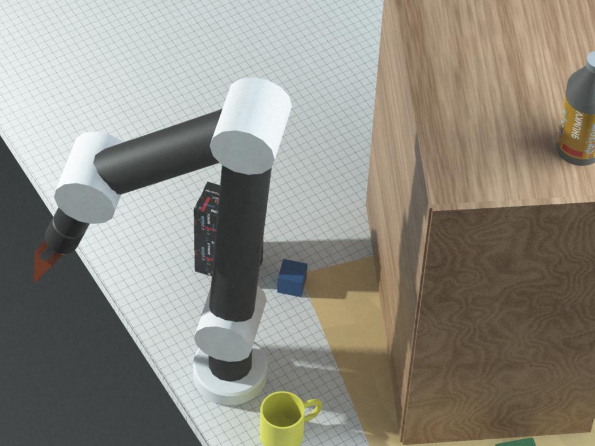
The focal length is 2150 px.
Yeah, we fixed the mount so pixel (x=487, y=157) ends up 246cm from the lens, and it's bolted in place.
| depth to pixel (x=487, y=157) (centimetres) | 246 |
